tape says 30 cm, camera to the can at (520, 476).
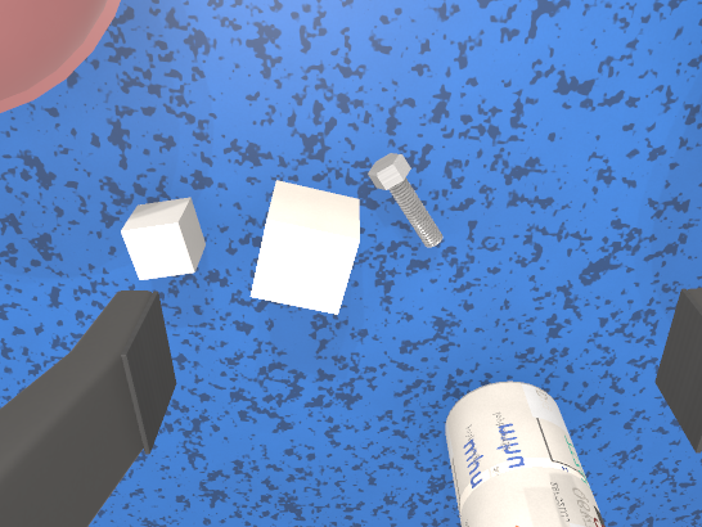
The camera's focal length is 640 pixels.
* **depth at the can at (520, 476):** 30 cm
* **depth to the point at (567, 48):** 26.6 cm
